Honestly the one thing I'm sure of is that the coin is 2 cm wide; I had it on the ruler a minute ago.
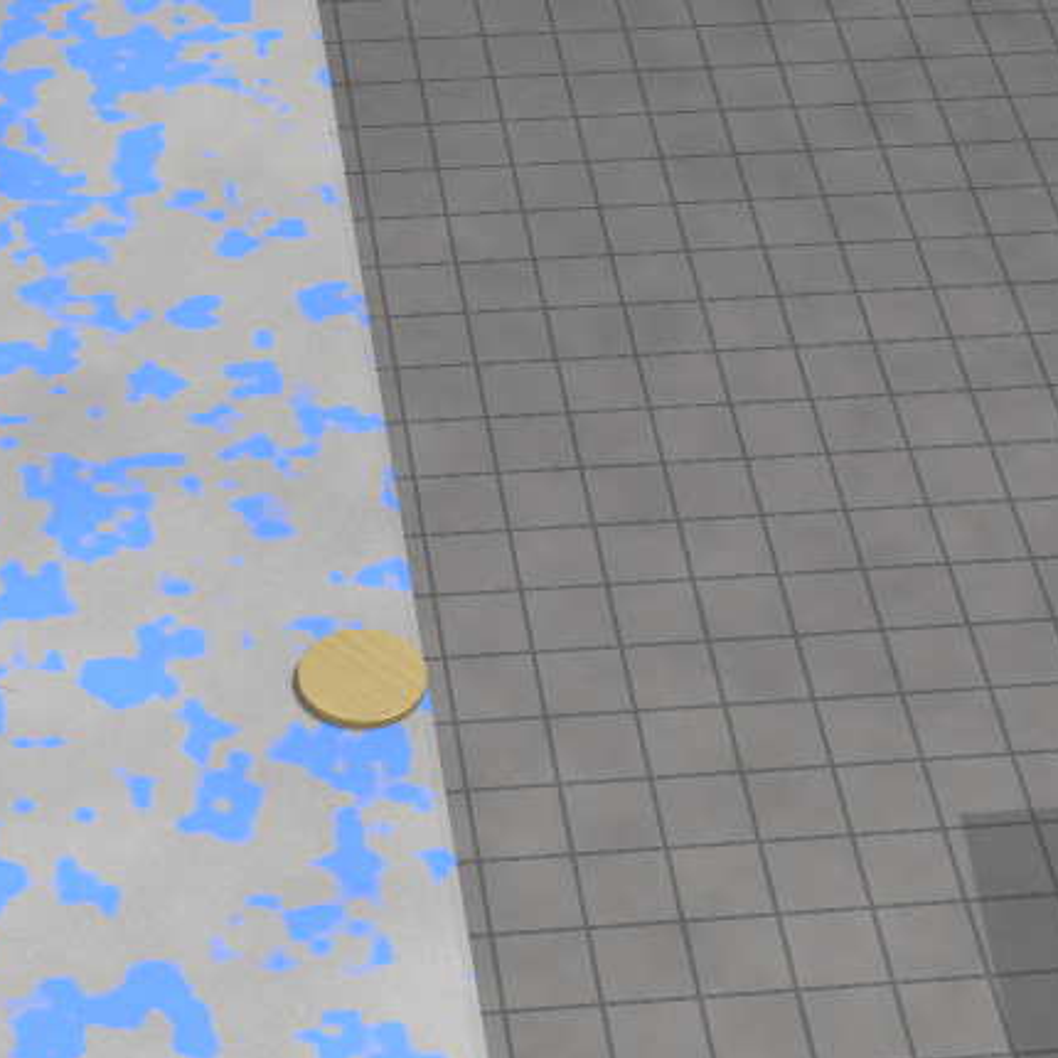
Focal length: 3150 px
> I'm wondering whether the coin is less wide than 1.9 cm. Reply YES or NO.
NO.
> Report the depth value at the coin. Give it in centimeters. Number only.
49.2
